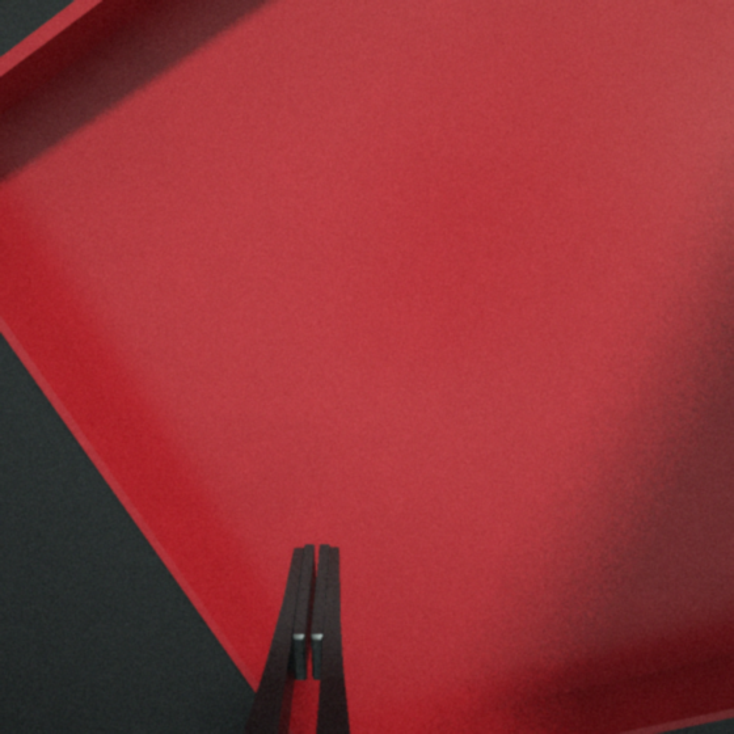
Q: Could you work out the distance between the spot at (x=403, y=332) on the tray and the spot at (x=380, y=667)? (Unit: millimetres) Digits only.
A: 138
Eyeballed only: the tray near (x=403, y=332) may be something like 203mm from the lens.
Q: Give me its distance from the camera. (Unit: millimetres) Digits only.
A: 195
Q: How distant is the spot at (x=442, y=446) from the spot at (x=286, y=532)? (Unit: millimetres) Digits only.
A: 68
